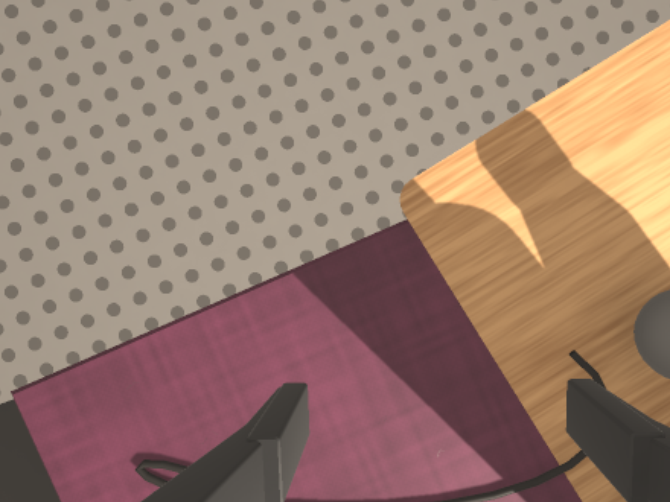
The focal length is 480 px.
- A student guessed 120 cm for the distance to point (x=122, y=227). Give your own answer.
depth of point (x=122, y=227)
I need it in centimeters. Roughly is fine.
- The depth is 92 cm.
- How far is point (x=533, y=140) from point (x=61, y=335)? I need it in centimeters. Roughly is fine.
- Approximately 93 cm.
